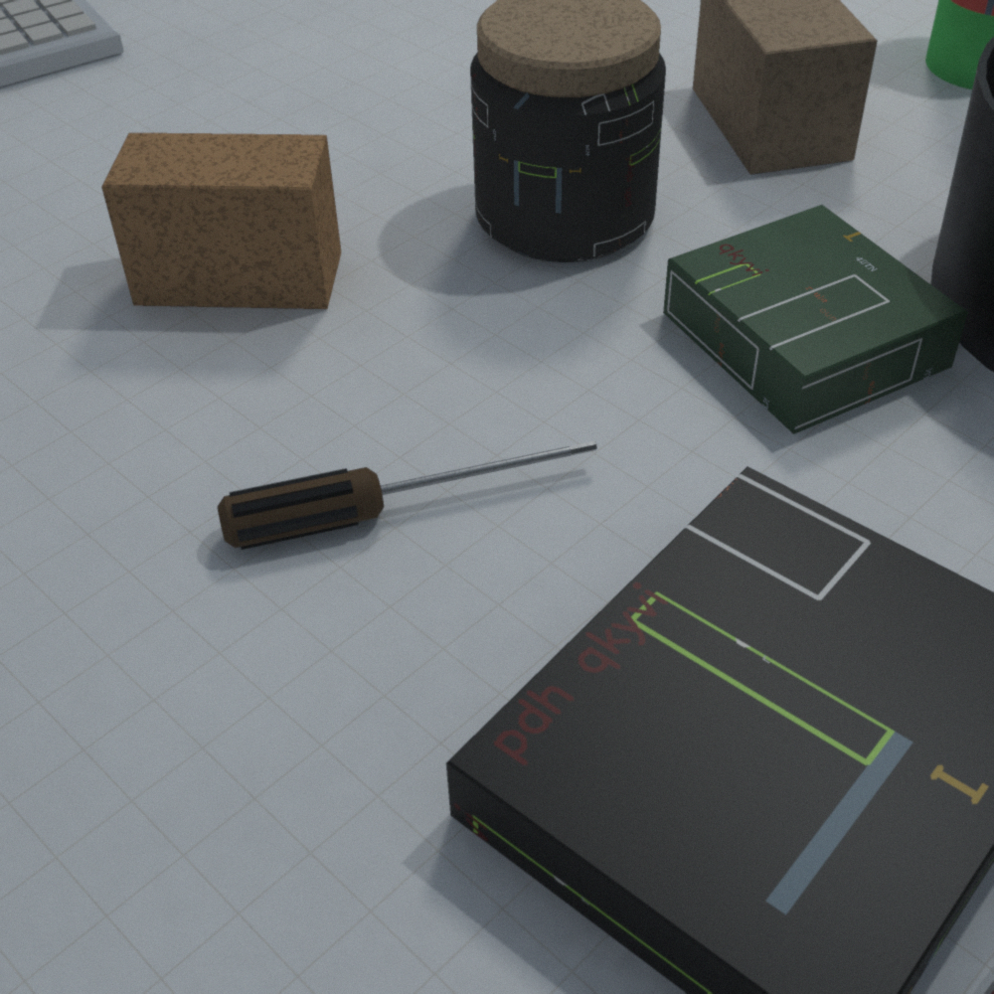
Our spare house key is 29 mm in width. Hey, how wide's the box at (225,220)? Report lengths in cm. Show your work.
Depth: about 54.2 cm
Edge pixels: (110, 219), (337, 222)
Size in the image = sqrt((337 - 110)^2 + (222 - 219)^2) = 227 px
Focal length: about 1300 px
True size = depth * size in the image / focal length = 54.2 * 227 / 1300 = 9.5 cm
